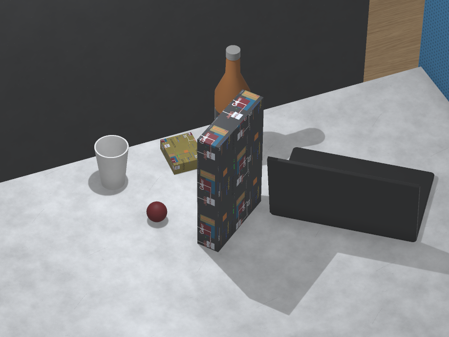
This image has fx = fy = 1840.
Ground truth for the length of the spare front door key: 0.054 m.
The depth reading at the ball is 3.8 m.
